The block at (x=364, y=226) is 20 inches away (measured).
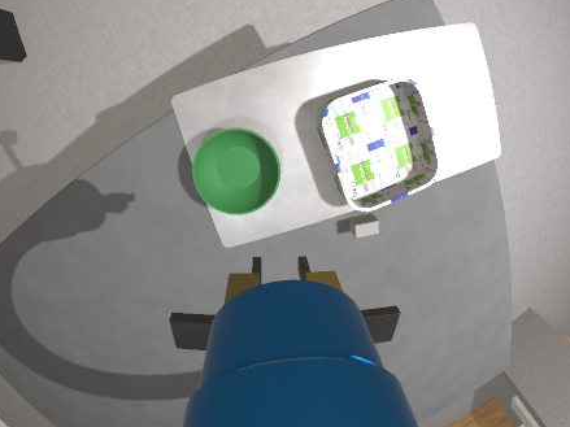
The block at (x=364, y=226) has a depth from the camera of 20 inches.
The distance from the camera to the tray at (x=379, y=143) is 19 inches.
